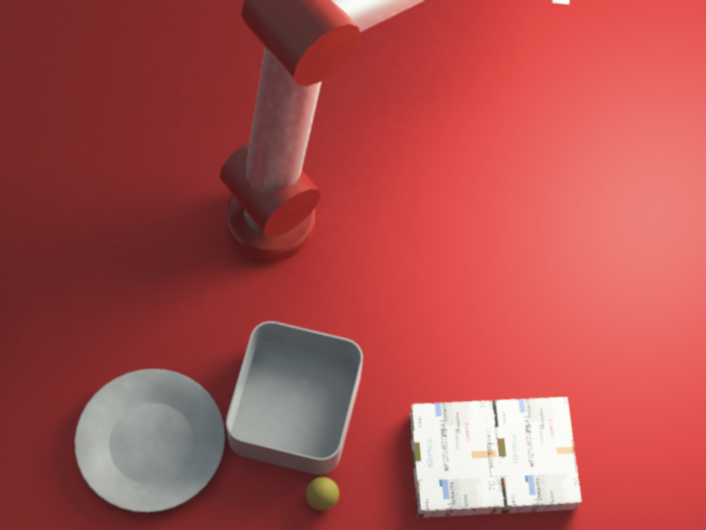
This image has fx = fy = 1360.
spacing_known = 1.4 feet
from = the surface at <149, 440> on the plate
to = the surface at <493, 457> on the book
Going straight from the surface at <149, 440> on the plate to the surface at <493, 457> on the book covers 1.4 feet.
